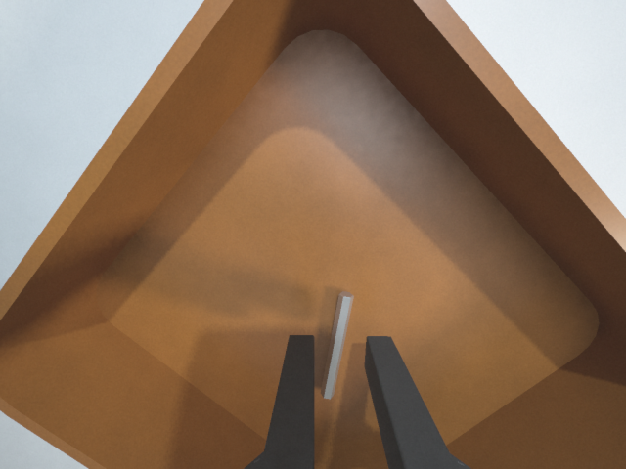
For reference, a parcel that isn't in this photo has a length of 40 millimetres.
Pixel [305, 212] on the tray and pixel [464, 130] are 56 millimetres apart.
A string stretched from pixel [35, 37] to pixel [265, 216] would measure 97 millimetres.
